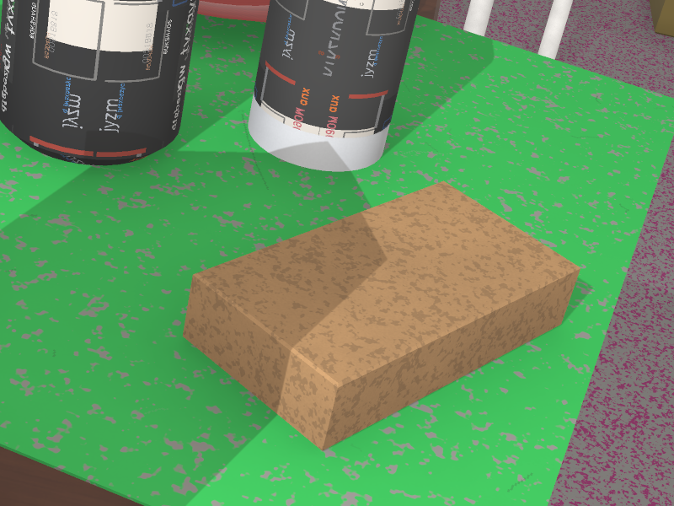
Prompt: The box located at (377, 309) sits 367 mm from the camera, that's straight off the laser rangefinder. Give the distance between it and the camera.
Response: 367 mm

